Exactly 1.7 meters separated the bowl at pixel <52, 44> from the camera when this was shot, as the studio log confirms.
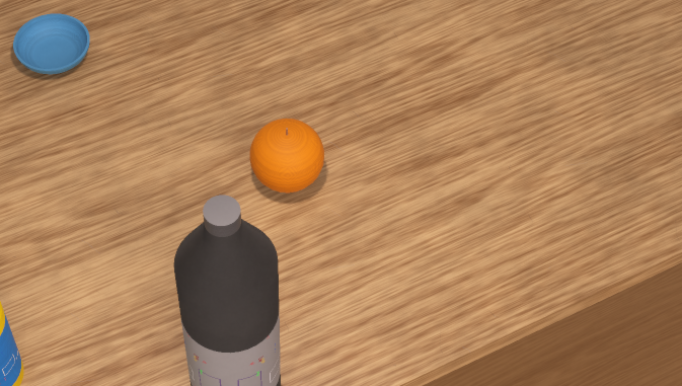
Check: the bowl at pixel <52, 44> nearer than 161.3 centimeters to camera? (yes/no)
no
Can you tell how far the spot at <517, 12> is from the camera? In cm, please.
~176 centimeters
